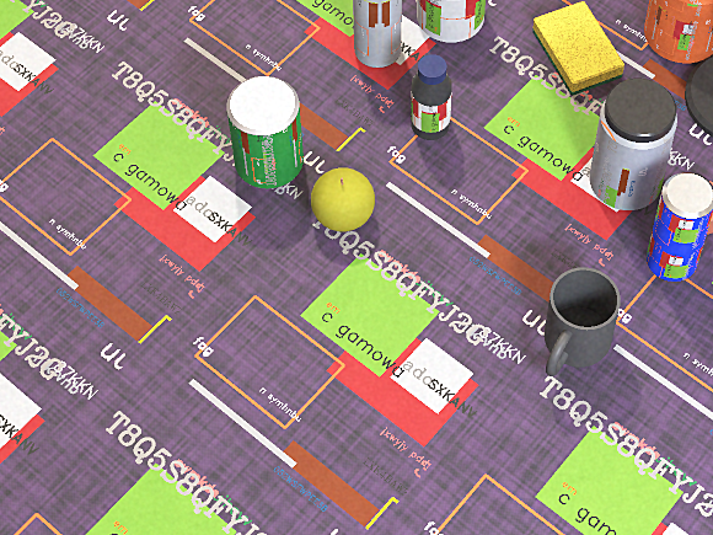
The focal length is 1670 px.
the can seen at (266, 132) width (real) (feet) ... 0.2
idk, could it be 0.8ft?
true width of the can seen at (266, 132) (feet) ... 0.2
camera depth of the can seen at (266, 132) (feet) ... 5.5
